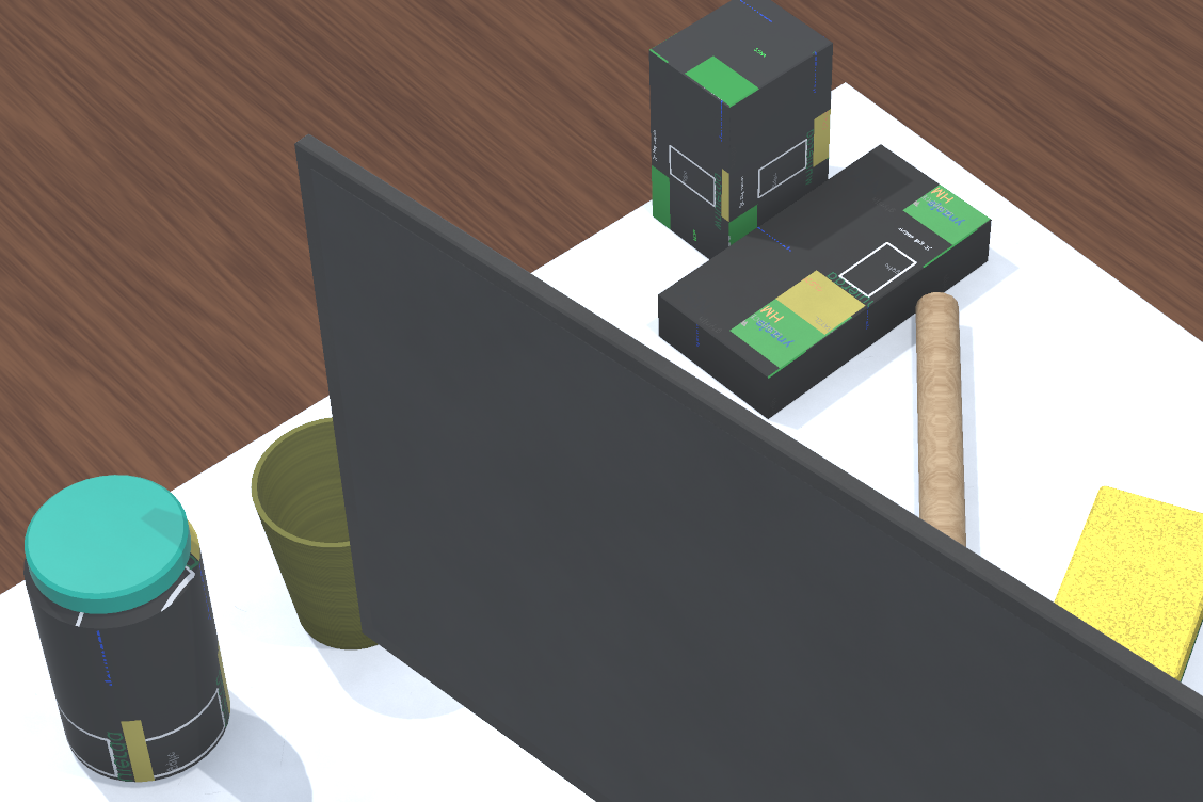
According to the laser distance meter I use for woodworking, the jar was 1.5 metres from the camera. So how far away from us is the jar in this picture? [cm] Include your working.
Distance ≈ 150.0 cm (your figure)
No estimate is needed, so the answer is 150.0 cm.
